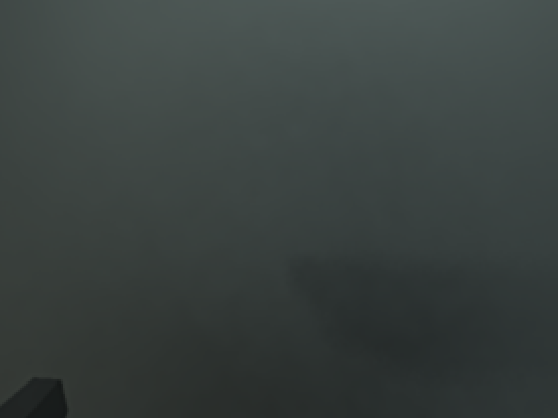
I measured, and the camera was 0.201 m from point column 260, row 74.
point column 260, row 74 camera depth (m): 0.201
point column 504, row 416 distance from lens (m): 0.227
